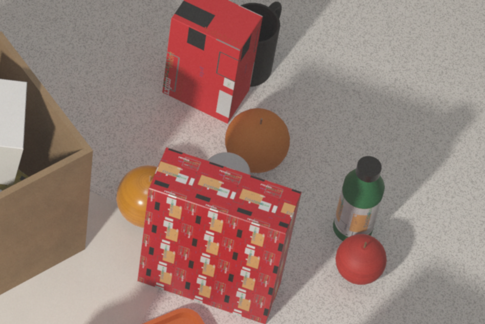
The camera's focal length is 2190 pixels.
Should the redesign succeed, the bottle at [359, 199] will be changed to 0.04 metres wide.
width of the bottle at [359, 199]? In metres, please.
0.05

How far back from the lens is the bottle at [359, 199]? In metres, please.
2.66

